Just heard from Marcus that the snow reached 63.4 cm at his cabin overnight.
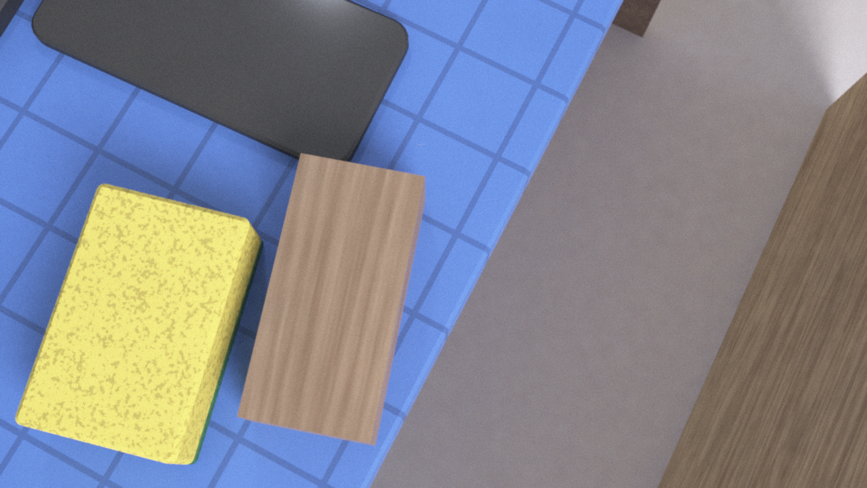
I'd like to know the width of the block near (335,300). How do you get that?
Depth ≈ 35.1 cm
Edge pixels: (269, 284), (402, 311)
Size in the image = √((402 − 269)² + (311 − 284)²) = 136 px
Focal length ≈ 910 px
Real size = depth × size in the image / focal length = 35.1 × 136 / 910 = 5.2 cm
